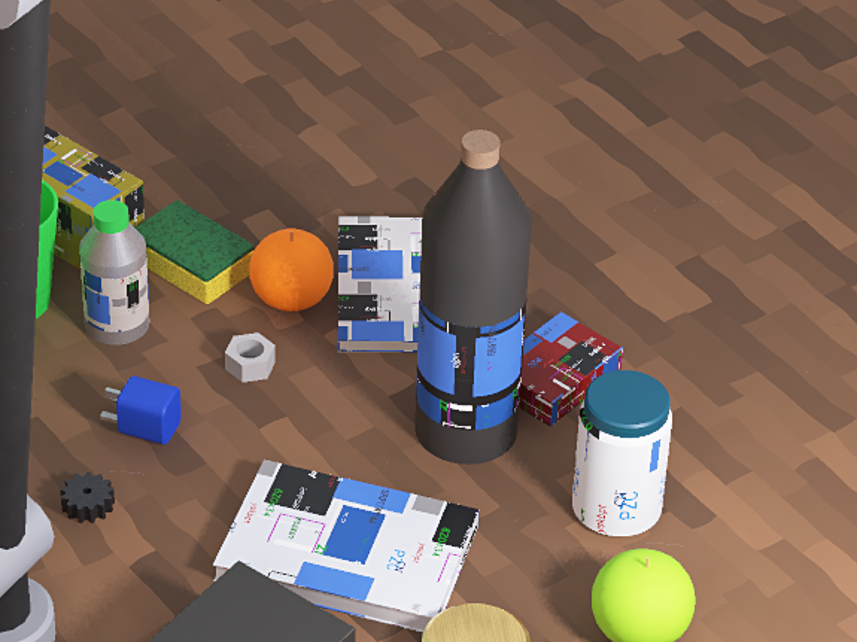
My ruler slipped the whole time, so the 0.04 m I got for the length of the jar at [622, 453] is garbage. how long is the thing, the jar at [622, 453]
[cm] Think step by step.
Distance ≈ 234.9 cm
Edges: (612, 535), (630, 371)
Span in the image = √((630 - 612)² + (535 - 371)²) = 165 px
Focal length ≈ 2900 px
Real span = distance · span in the image / focal length = 234.9 · 165 / 2900 = 13.4 cm
